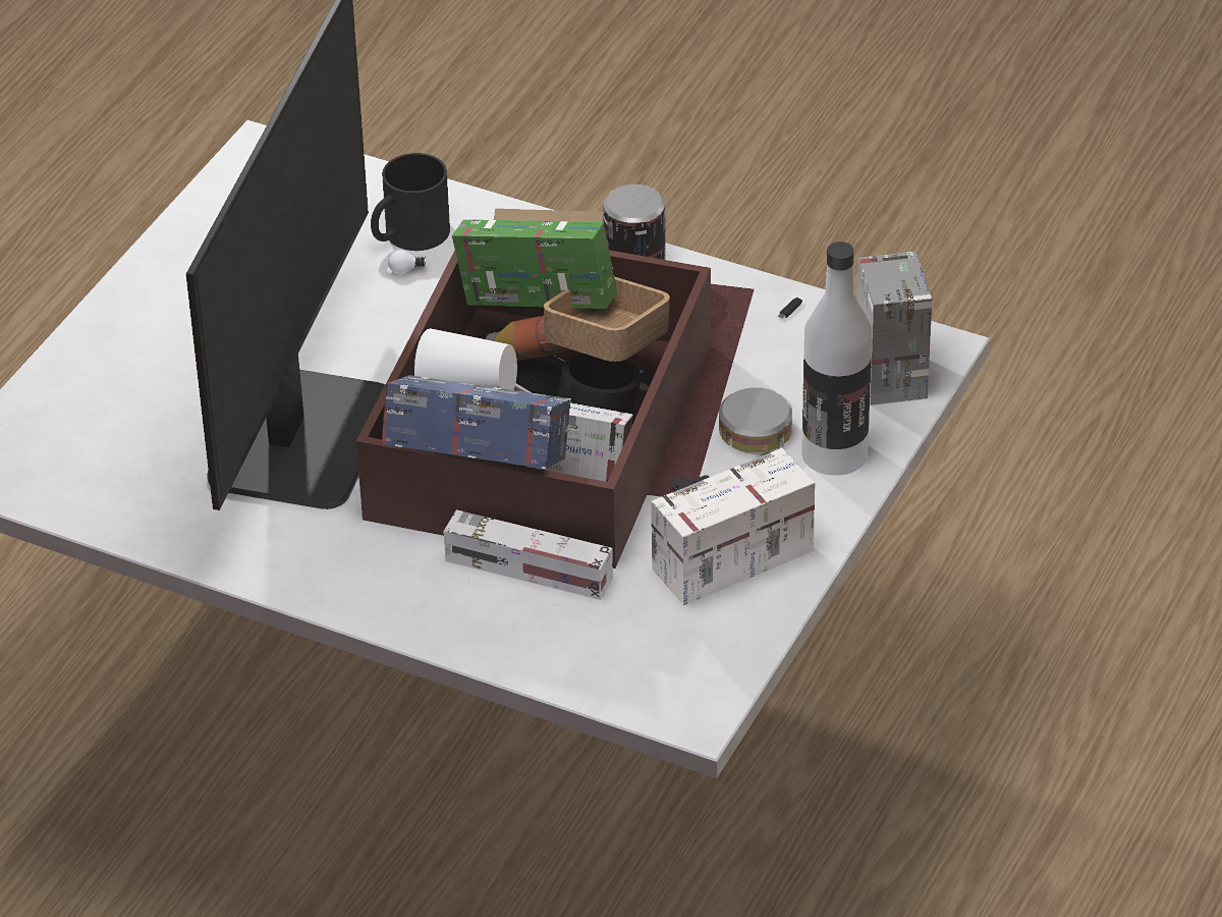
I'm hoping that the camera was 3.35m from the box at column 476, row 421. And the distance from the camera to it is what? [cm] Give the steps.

Actual size ≈ 20.5 cm
Endpoints: (385, 408), (566, 435)
Size in pixels = sqrt((566 - 385)^2 + (435 - 408)^2) = 183 px
Focal length ≈ 3940 px
Distance from the camera = focal length * actual size / size in pixels = 3940 * 20.5 / 183 = 441.4 cm
